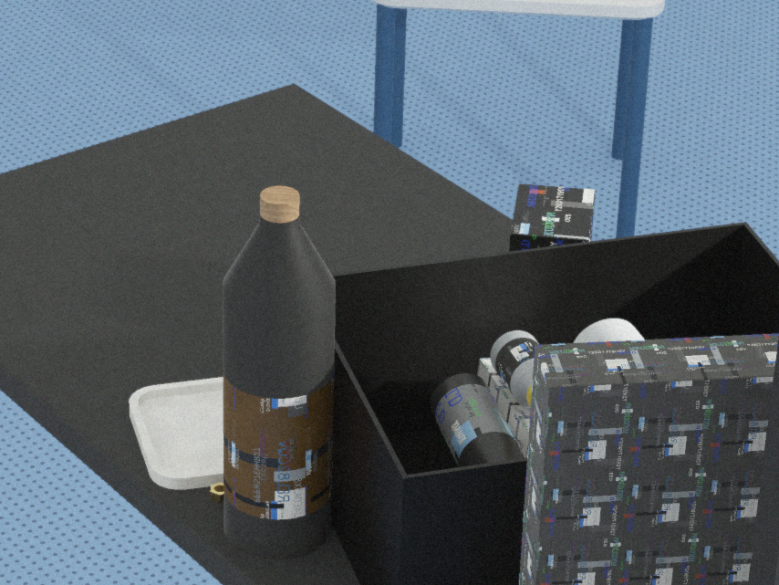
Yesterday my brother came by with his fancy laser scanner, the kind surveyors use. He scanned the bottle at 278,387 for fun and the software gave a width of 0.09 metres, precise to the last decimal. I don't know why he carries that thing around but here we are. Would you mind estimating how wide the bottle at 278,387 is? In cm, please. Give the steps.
Real span = 9.0 cm (as stated)
There's nothing to calculate: the width is 9.0 cm.
